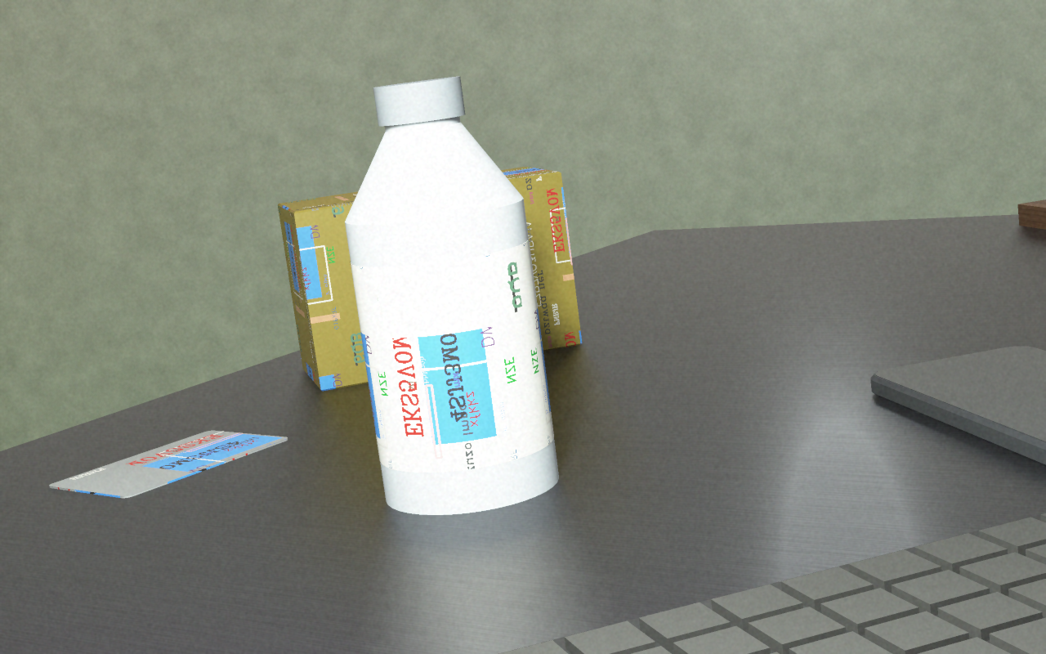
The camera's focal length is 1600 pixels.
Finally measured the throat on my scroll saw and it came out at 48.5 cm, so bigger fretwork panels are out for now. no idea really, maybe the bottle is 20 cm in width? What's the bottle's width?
~6.1 cm

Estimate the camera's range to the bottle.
~52.9 cm

